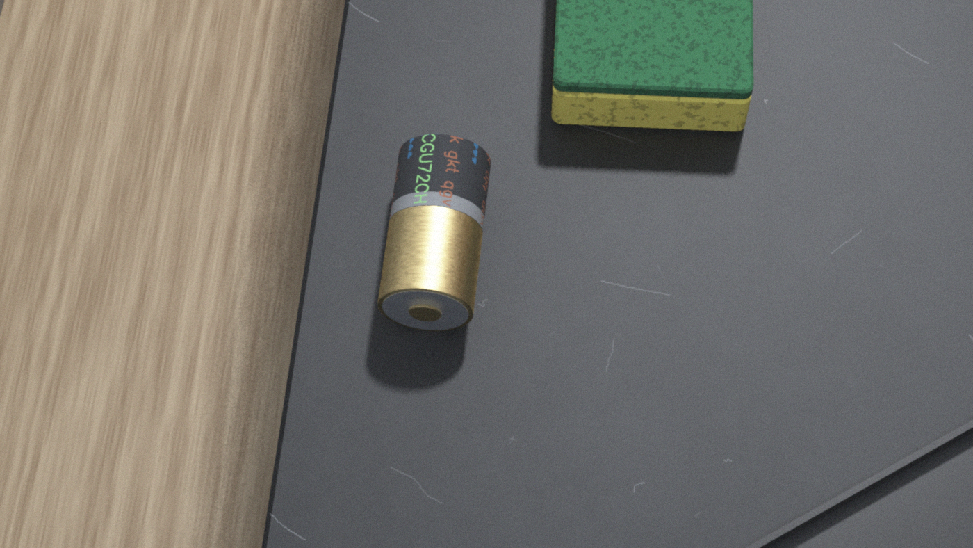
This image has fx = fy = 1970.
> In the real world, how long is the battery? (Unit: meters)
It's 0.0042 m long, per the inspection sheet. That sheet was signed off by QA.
I think there's been a mix-up: it looks like 0.068 m, not 0.0042 m.
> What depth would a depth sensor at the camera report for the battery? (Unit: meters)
approximately 0.667 m
